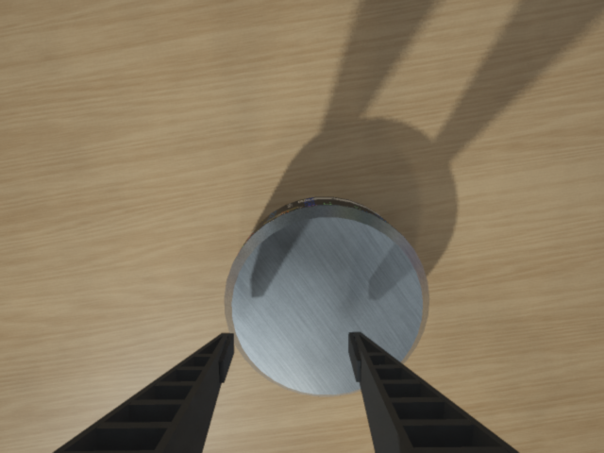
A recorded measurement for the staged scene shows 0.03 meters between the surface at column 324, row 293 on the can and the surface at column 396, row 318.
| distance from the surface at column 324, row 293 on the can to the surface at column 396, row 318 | 0.03 meters |
